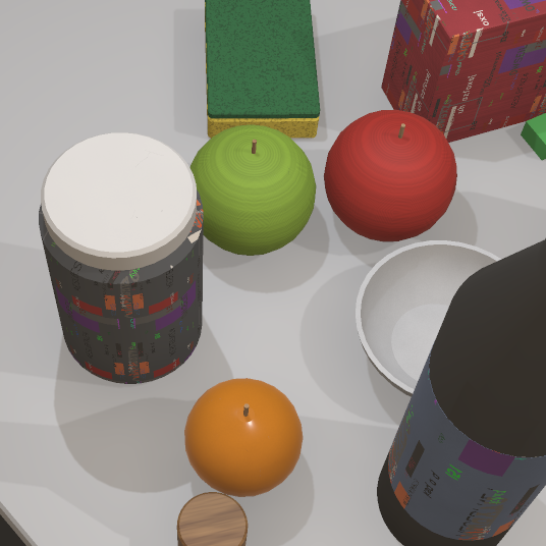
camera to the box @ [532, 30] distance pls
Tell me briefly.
63.6 cm or so.
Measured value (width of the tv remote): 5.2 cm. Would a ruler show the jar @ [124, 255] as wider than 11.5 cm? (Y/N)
N
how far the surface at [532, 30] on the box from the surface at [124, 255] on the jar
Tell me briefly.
Just about 30.9 cm.
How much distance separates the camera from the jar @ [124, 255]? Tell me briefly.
Roughly 49.8 cm from the viewpoint.
